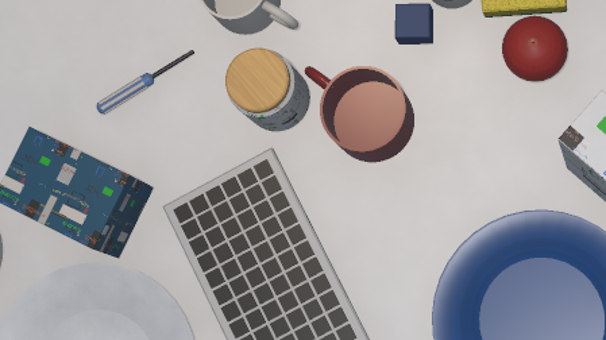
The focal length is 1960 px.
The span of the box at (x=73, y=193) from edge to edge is 0.08 m.
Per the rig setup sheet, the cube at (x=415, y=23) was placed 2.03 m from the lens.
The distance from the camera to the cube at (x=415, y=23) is 2.03 m.
